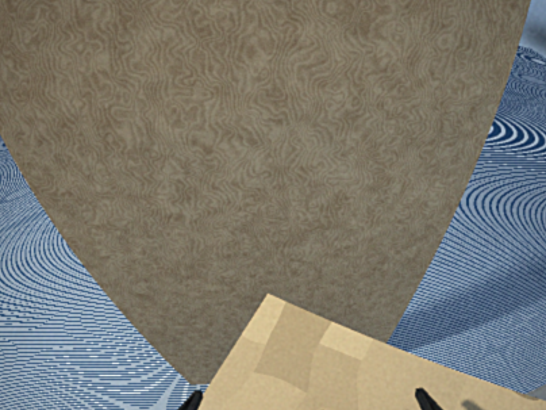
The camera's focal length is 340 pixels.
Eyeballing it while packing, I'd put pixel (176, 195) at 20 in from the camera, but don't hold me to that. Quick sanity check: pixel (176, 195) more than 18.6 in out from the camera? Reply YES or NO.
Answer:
NO
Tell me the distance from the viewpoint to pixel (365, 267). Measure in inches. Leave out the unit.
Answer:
22.1
